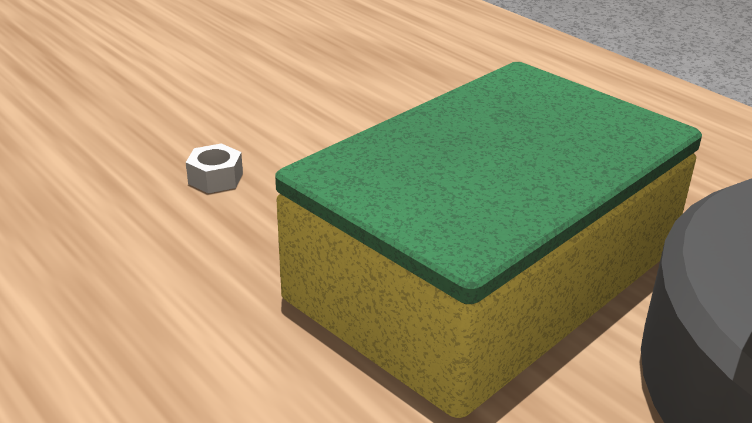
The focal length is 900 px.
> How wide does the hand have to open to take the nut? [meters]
0.02 m
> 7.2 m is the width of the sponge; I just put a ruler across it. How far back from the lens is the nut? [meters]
0.29 m
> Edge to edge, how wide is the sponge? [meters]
7.2 m can't be right. It looks like about 0.07 m.
